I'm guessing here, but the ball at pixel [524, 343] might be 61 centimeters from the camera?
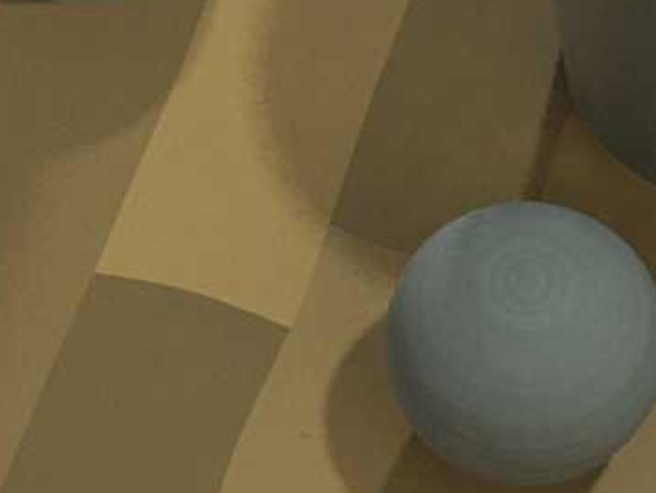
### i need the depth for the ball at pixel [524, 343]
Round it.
Roughly 37 centimeters from the viewpoint.

